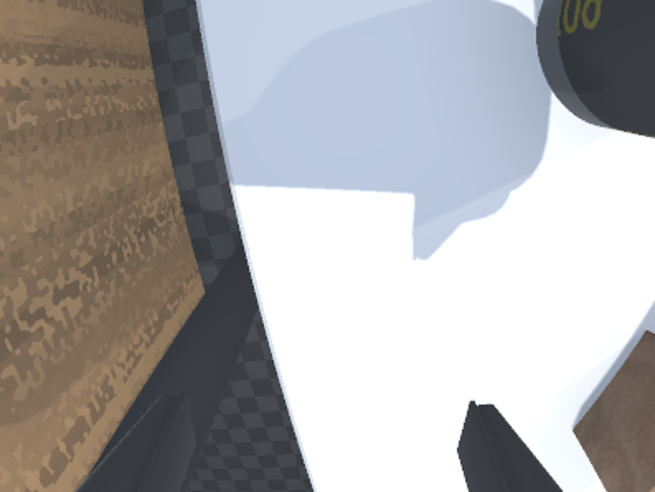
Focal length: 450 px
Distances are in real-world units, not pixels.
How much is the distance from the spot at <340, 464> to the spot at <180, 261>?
0.797 metres

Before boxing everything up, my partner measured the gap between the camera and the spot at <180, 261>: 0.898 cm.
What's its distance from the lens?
About 0.898 metres, going by the photo. Is 0.898 cm a typo?

